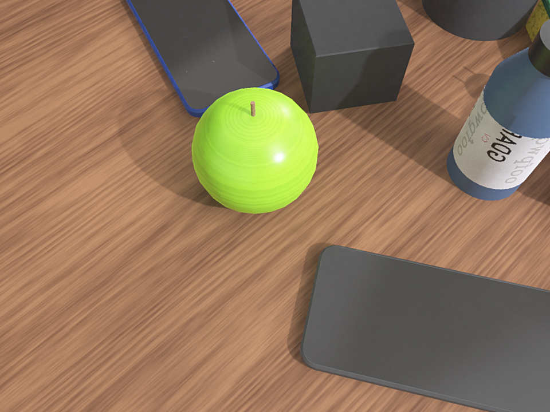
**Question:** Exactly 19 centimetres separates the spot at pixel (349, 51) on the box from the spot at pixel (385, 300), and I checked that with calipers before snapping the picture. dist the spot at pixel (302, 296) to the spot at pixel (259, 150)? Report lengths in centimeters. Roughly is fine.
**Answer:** 11 centimetres.

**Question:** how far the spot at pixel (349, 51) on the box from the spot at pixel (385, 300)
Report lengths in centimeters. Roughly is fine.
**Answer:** 19 centimetres.

